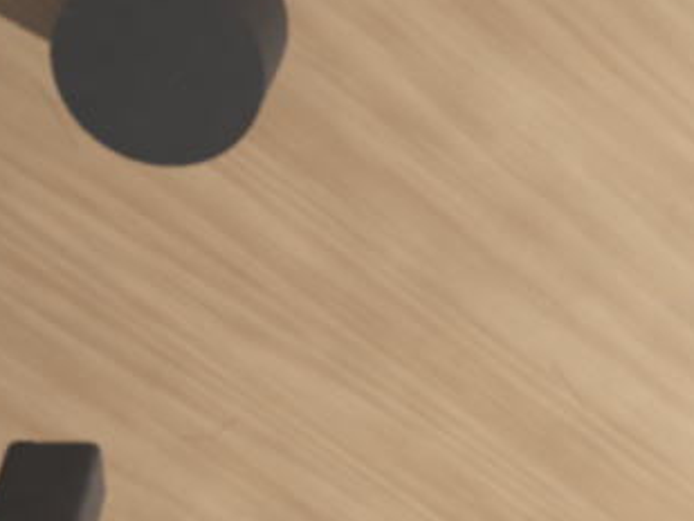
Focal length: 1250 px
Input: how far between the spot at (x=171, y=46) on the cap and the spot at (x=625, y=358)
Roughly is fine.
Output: 12cm
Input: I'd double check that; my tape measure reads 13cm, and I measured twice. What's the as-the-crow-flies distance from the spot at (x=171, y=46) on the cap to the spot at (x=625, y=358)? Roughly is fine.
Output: 13cm
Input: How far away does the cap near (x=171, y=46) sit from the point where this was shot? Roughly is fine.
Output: 24cm
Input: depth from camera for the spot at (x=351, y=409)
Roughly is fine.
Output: 31cm
